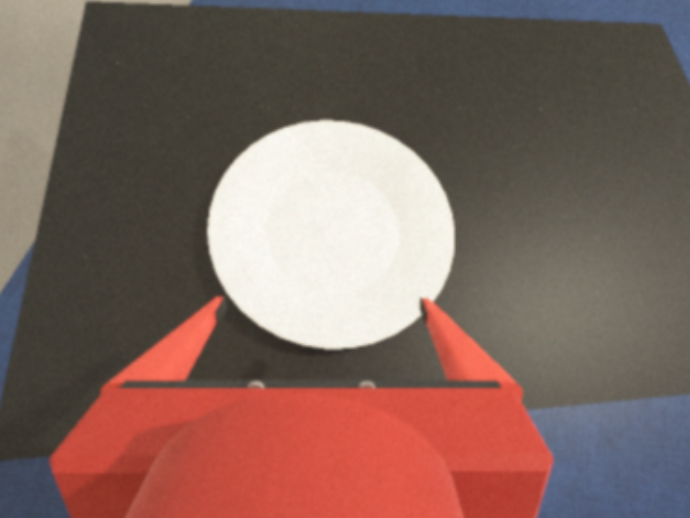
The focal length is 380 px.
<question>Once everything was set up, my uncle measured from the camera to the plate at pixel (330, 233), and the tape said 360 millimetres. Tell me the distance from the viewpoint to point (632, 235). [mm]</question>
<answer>399 millimetres</answer>
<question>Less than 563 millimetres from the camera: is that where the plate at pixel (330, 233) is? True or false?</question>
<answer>True</answer>
